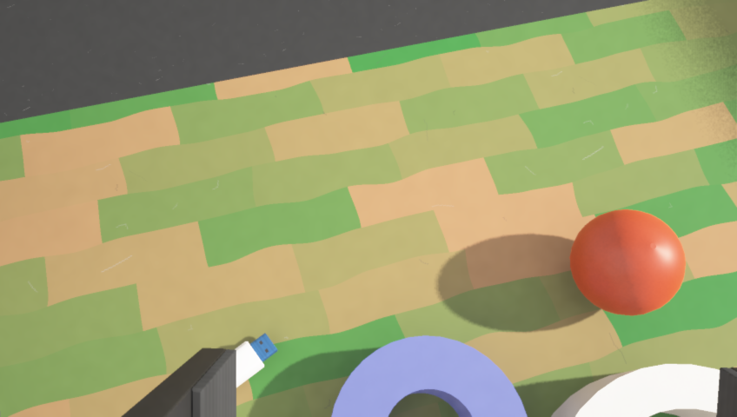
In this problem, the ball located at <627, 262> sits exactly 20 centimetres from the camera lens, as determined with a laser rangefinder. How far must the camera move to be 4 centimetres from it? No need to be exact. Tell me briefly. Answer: That comes to 16 centimetres.
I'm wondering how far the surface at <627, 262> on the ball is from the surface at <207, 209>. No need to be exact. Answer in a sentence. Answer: A string stretched from the surface at <627, 262> on the ball to the surface at <207, 209> would measure 16 centimetres.
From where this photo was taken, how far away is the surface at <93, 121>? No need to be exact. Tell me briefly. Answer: The surface at <93, 121> is at a depth of 25 centimetres.
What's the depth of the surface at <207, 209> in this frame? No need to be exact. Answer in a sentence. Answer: Seen from the camera, the surface at <207, 209> lies at a depth of 23 centimetres.
